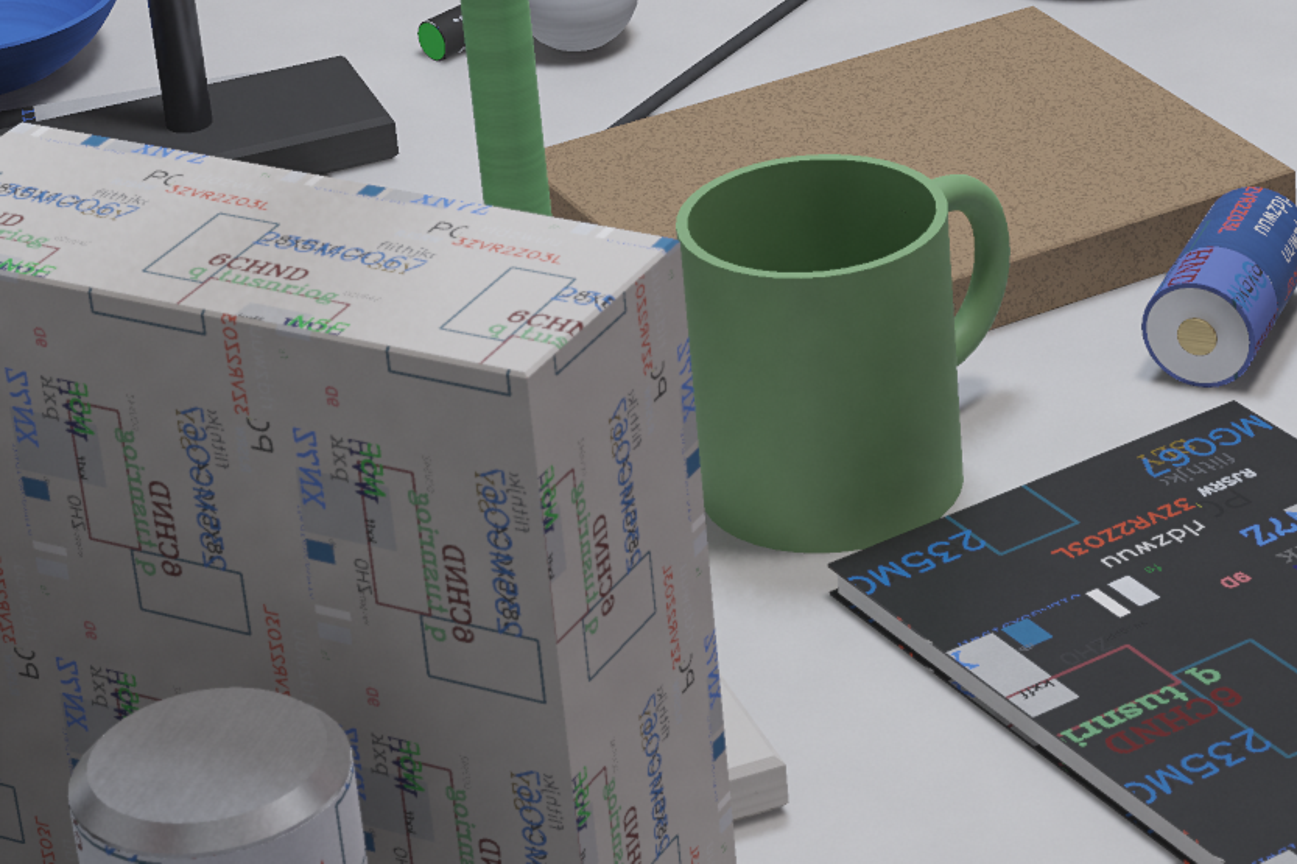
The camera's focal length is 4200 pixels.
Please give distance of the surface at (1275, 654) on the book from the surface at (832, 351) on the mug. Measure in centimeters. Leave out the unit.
13.9

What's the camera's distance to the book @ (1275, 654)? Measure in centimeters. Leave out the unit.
103

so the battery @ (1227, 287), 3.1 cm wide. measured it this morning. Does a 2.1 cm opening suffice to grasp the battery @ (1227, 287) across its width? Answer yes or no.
No

